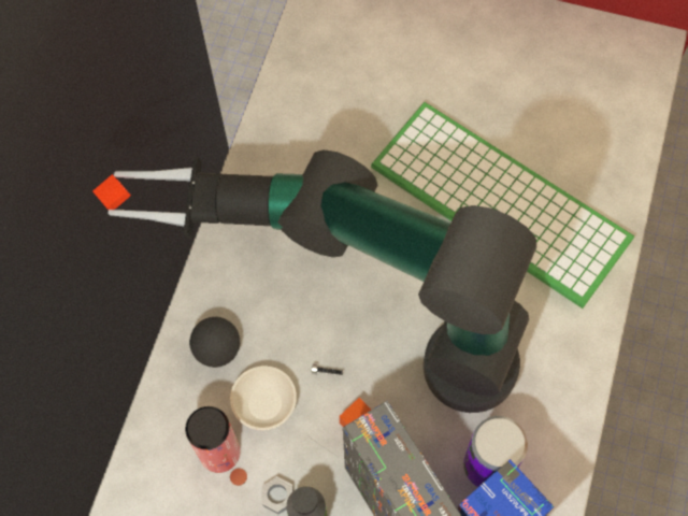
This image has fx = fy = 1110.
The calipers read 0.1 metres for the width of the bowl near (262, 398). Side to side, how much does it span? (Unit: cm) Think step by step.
True size = 10.0 cm, as given
There's nothing to calculate: the width is 10.0 cm.
